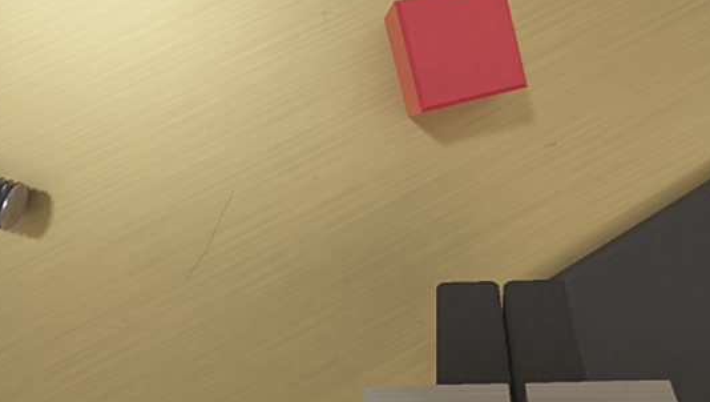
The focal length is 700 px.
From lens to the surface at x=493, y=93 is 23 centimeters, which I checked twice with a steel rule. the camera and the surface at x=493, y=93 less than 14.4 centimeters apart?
no

